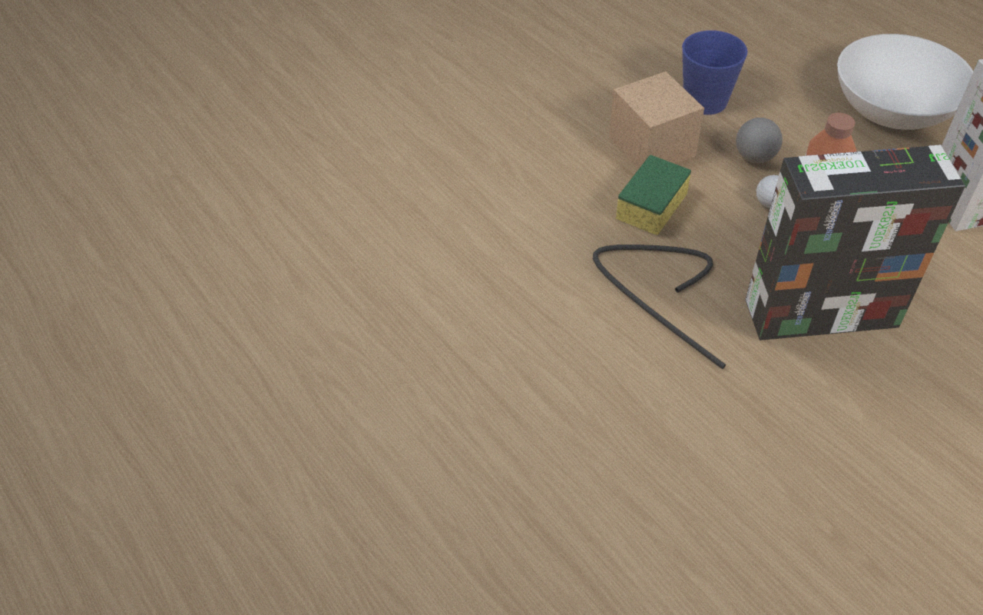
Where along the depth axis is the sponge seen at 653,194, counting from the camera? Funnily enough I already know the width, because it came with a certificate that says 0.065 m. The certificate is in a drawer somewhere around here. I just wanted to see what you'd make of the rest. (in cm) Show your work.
Actual span = 6.5 cm (given)
Edges: (631, 178), (675, 210)
Span in pixels = sqrt((675 - 631)^2 + (210 - 178)^2) = 54 px
Focal length ≈ 990 px
Distance = focal length * actual span / span in pixels = 990 * 6.5 / 54 = 119.2 cm
